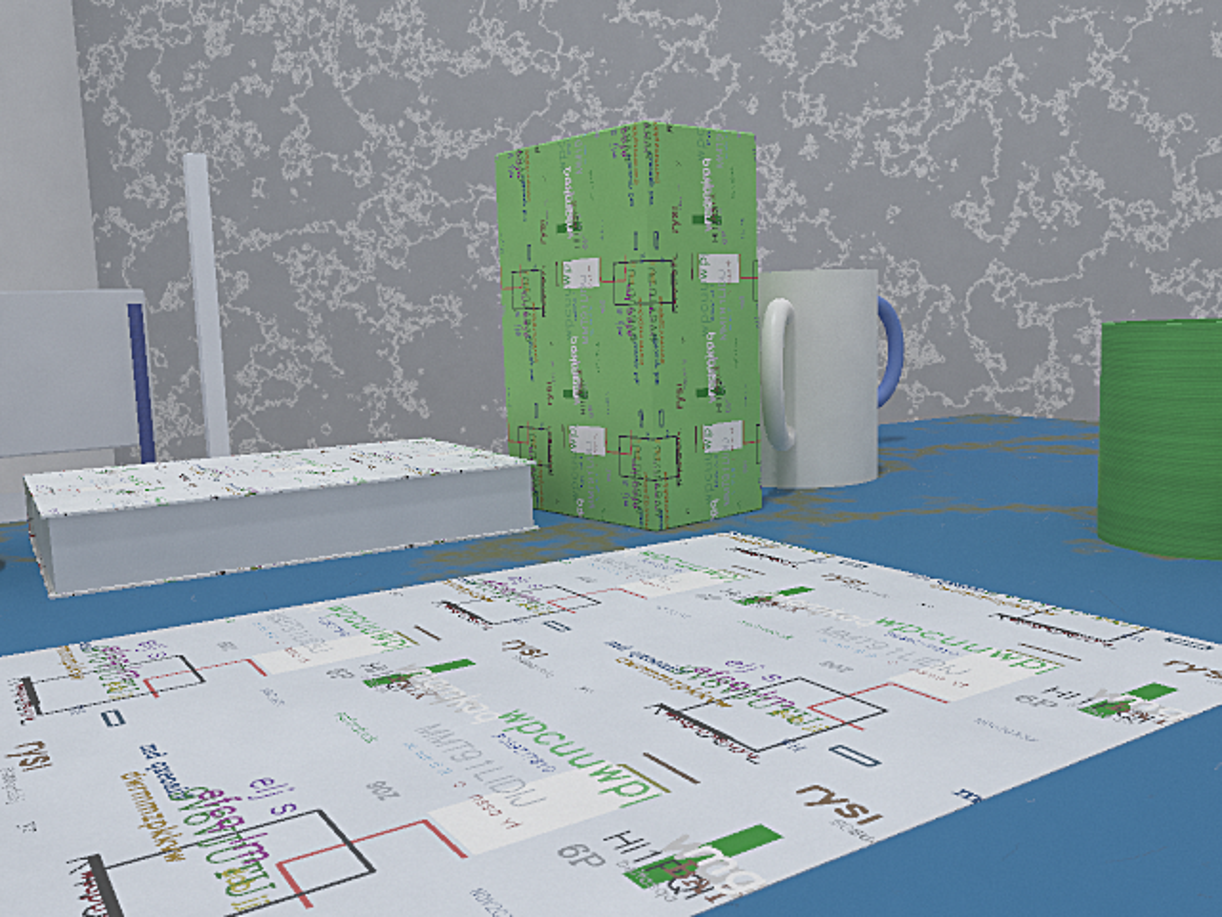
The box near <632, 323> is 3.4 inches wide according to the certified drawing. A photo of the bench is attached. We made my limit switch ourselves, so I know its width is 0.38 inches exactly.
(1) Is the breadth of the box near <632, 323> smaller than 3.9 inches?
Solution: Yes
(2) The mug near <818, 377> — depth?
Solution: 15.6 inches
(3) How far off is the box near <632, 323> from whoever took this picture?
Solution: 12.9 inches
